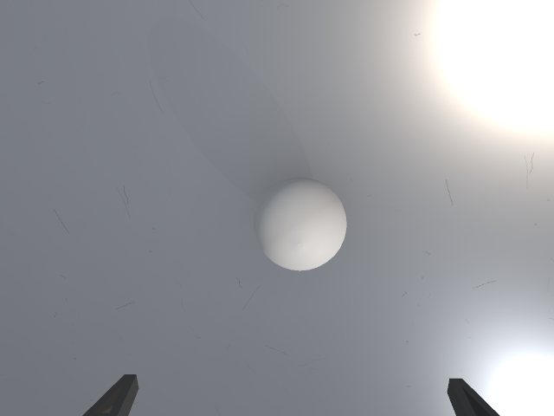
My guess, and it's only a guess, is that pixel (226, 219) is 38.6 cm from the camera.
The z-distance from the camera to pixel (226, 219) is 21.4 cm.
